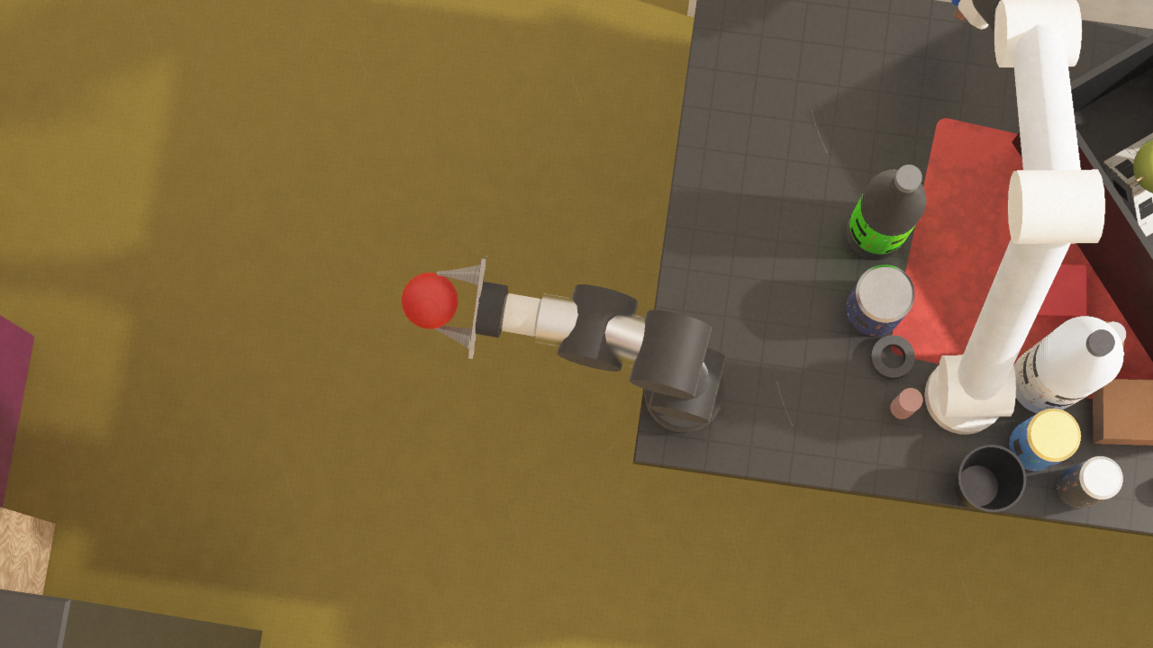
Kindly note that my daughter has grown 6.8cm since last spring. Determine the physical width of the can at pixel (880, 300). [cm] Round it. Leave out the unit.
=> 7
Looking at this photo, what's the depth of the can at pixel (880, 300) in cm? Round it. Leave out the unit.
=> 262
